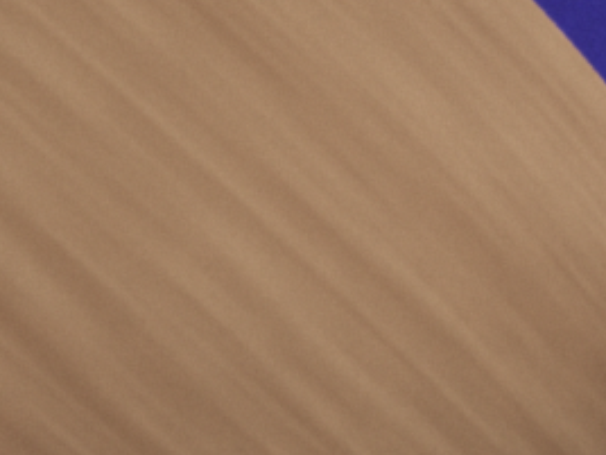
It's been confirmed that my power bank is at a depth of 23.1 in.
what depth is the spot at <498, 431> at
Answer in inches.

about 6.1 in

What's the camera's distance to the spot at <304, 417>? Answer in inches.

about 5.8 in

